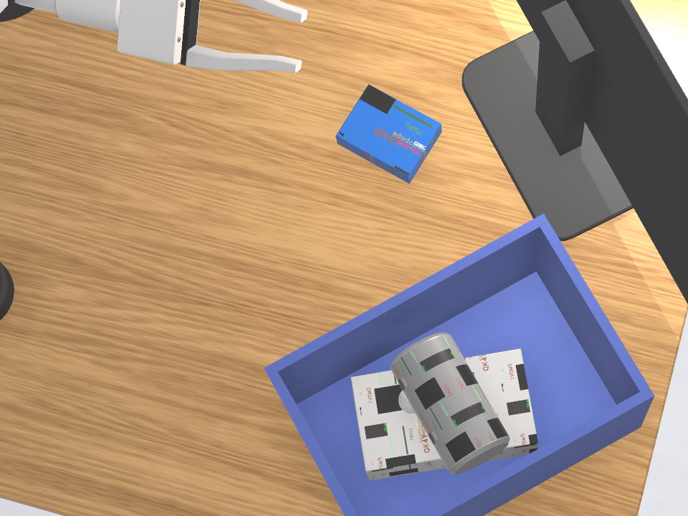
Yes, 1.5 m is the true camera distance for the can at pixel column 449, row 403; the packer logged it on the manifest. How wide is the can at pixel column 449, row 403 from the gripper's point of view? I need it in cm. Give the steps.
Distance ≈ 150.0 cm (given)
Endpoints: (419, 419), (479, 385)
Span in the image = √((479 − 419)² + (419 − 385)²) = 69 px
Focal length ≈ 1850 px
Real span = distance × span in the image / focal length = 150.0 × 69 / 1850 = 5.6 cm
